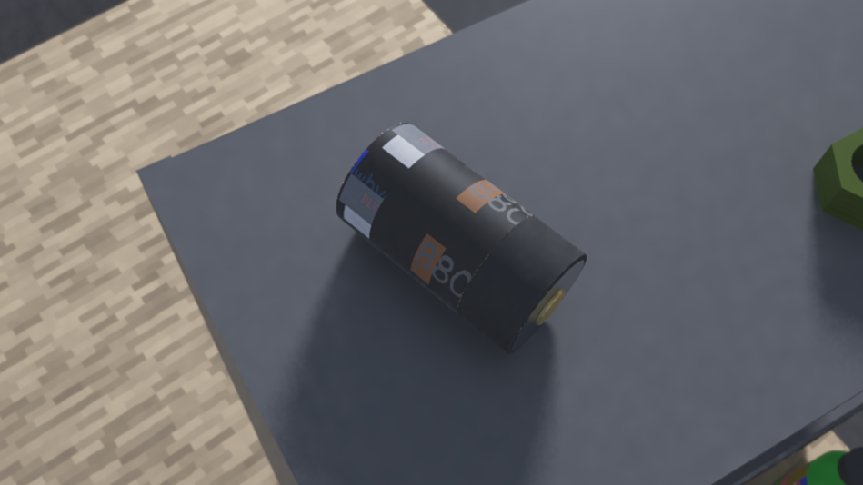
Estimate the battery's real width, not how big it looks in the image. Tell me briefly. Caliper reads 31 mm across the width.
The stated value is 31 mm.
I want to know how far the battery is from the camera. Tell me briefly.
That's 227 mm.
